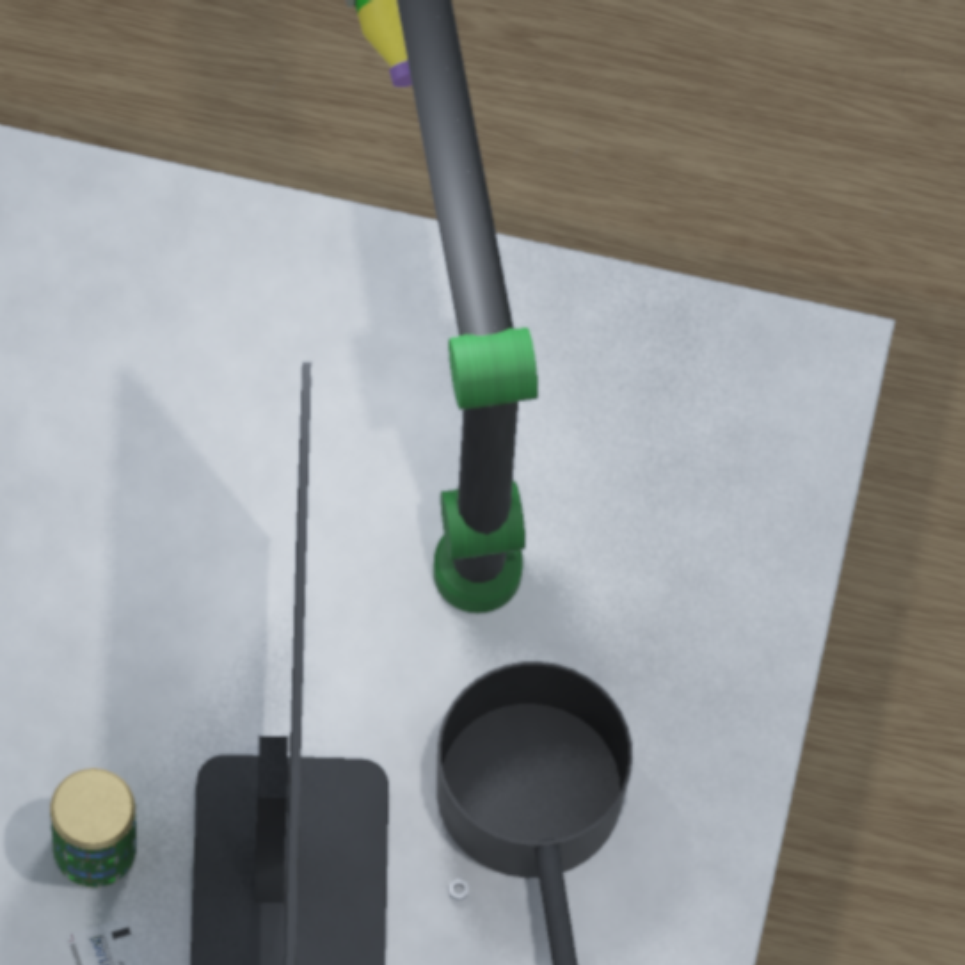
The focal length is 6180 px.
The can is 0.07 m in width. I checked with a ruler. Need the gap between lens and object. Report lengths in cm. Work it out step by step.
Real span = 7.0 cm (given)
Endpoints: (52, 828), (135, 828)
Span in the image = 135 - 52 = 83 px
Distance = focal length * real span / span in the image = 6180 * 7.0 / 83 = 521.2 cm
